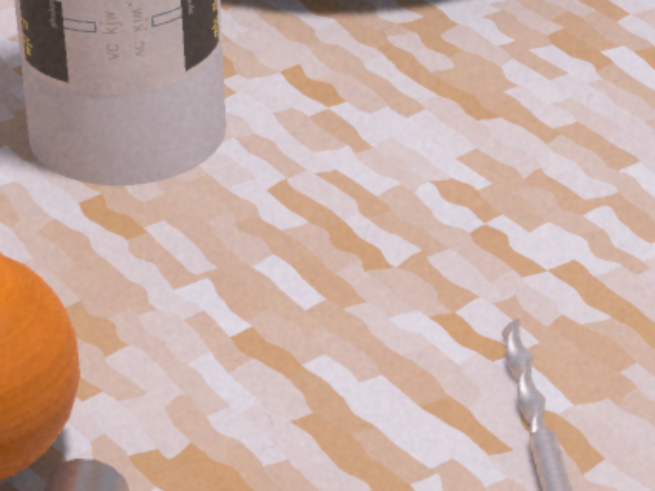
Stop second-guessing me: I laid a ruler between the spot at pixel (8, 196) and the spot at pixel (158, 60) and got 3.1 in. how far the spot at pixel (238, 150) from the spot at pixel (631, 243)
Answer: 6.2 in
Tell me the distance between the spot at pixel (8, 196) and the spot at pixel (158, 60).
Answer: 3.1 in
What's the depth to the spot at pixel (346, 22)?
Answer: 41.4 in
